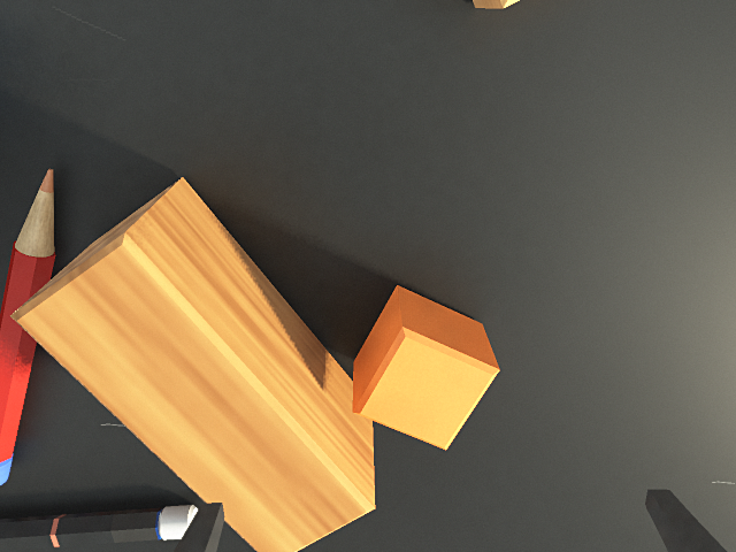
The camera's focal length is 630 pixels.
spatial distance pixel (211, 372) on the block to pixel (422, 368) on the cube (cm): 5
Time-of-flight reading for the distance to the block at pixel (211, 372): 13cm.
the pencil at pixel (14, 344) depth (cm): 17
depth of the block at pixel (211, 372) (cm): 13
